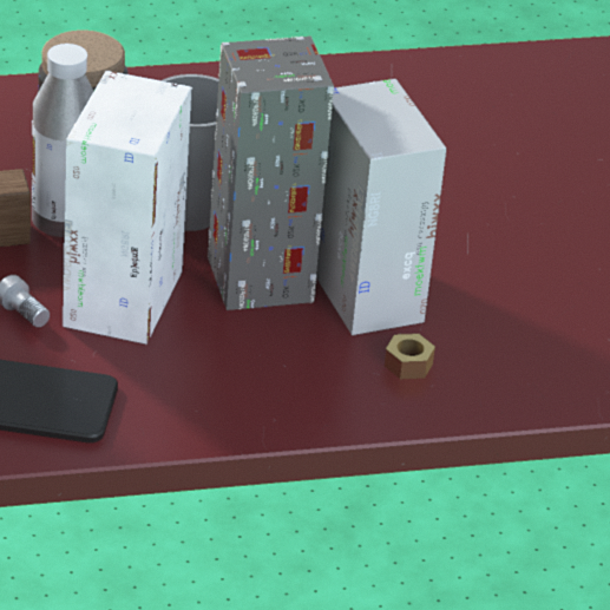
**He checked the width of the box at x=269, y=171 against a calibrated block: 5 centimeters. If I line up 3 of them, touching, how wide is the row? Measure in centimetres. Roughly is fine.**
15 centimeters

